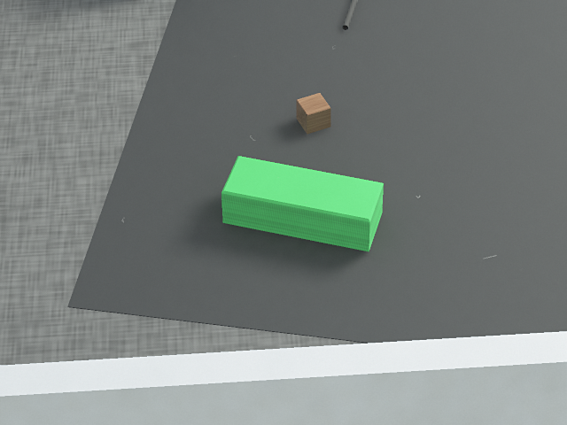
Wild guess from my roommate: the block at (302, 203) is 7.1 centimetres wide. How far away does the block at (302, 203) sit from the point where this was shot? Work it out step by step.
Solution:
Actual span: about 5.1 cm
Edges: (295, 236), (308, 169)
Apparent span = sqrt((308 - 295)^2 + (236 - 169)^2) = 68 px
Focal length: about 1510 px
Distance from the camera = focal length * actual span / apparent span = 1510 * 5.1 / 68 = 113.2 cm
